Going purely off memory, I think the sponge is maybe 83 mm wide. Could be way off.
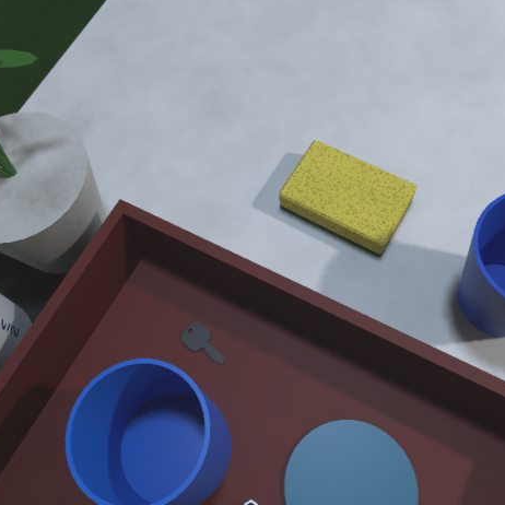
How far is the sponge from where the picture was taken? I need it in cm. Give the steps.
True size ≈ 6.9 cm
Endpoints: (328, 232), (363, 160)
Size in pixels = √((363 − 328)² + (232 − 160)²) = 80 px
Focal length ≈ 580 px
Distance from the camera = focal length × true size ÷ size in pixels = 580 × 6.9 ÷ 80 = 50.0 cm
